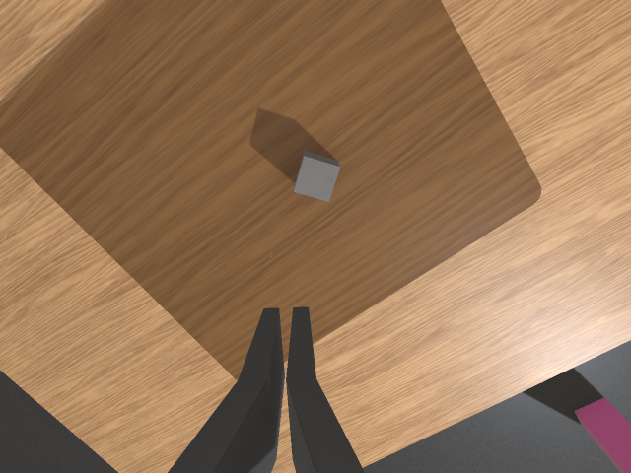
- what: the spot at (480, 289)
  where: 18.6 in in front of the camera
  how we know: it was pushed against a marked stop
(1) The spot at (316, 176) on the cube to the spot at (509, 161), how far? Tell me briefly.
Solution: Straight line: 8.3 in.
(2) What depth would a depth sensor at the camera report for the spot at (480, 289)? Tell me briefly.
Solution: 18.6 in, as you mentioned.
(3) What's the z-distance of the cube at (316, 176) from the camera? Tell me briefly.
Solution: That's 15 in.
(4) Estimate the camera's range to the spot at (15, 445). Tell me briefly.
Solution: That's 62.8 in.
